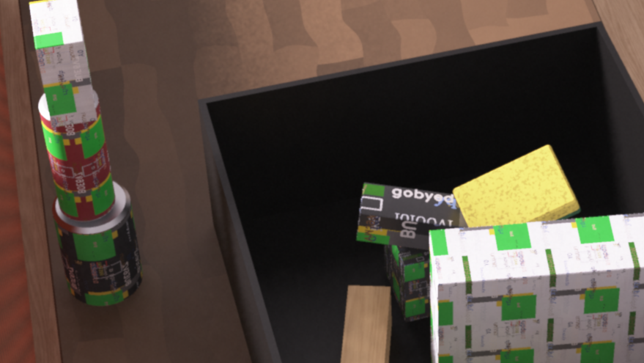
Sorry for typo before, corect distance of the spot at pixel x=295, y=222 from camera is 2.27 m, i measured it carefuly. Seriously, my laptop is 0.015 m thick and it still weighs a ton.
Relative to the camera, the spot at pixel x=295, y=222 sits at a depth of 2.27 m.
